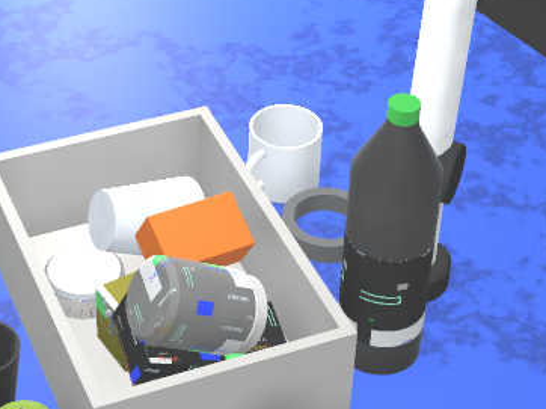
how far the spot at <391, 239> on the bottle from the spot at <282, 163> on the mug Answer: ~0.31 m.
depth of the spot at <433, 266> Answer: ~1.69 m.
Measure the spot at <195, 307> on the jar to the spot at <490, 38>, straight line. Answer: ~0.81 m.
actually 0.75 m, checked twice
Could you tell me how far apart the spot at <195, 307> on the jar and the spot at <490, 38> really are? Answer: 0.75 m.
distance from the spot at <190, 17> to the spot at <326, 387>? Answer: ~0.68 m.
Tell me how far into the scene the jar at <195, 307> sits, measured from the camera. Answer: ~1.33 m.
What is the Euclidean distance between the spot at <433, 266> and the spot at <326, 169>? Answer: ~0.21 m.
